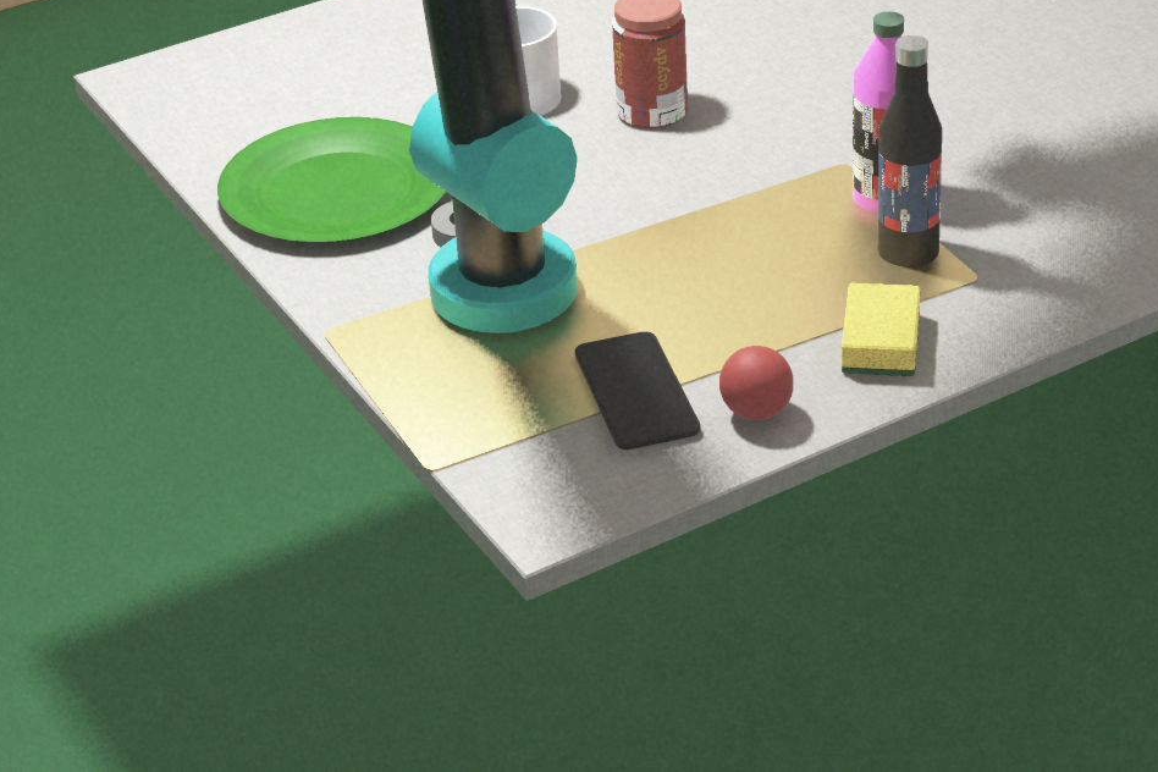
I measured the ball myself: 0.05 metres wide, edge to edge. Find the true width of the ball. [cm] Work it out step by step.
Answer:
Actual size ~ 5.0 cm (your figure)
No estimate is needed, so the answer is 5.0 cm.
